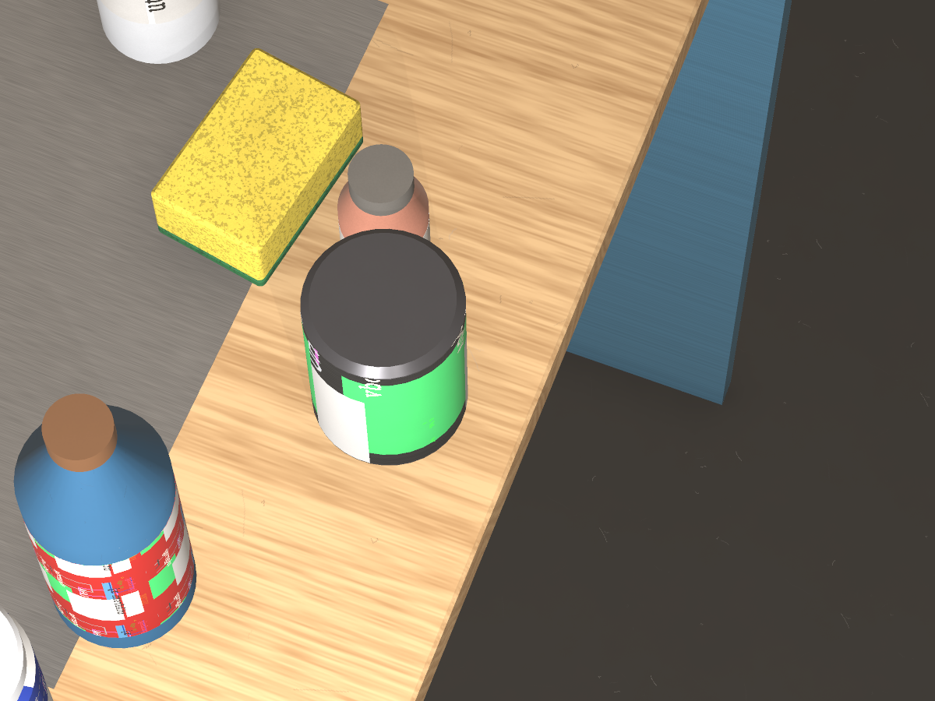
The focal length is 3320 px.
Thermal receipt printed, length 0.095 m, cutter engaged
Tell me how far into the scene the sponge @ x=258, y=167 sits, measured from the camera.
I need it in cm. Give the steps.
Real size ≈ 7.0 cm
Endpoints: (199, 125), (318, 207)
Apparent size = √((318 - 199)² + (207 - 125)²) = 145 px
Depth = focal length · real size / apparent size = 3320 · 7.0 / 145 = 160.3 cm
